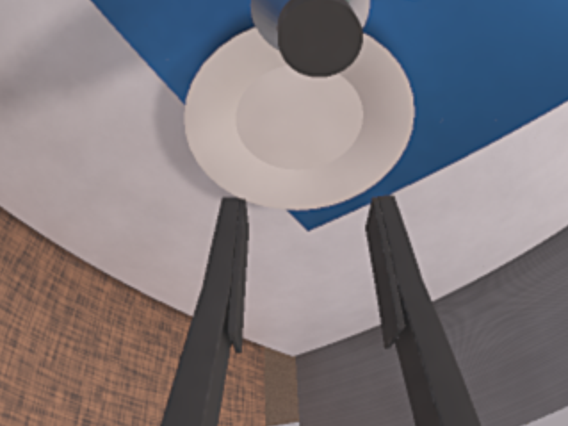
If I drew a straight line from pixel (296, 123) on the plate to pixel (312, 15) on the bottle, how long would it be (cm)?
18.7 centimeters.
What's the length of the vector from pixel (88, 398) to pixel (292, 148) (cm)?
43.7 centimeters.
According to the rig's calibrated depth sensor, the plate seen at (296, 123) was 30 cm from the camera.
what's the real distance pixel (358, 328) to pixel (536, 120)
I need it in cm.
42.8 centimeters.
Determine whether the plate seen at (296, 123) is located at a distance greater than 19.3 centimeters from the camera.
Yes.
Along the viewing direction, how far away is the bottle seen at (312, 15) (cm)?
11.3 centimeters.
